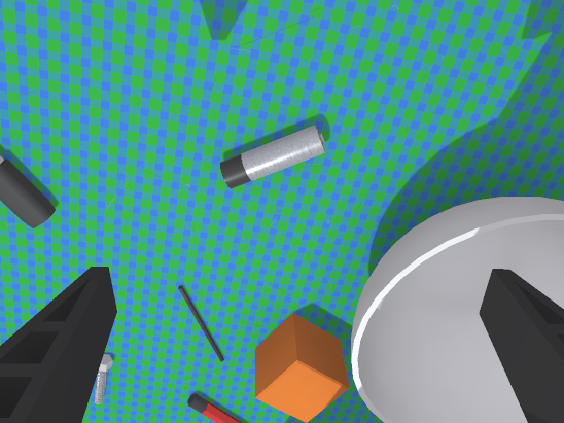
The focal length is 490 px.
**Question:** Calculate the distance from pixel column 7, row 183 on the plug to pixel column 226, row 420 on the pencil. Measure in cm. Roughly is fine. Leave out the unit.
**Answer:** 21

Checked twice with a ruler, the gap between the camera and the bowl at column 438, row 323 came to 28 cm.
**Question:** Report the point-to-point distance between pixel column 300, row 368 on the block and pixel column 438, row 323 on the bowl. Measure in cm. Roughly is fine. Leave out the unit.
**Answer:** 9

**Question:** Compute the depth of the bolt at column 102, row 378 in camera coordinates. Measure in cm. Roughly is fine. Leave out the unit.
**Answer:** 29

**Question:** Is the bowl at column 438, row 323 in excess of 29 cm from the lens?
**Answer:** no

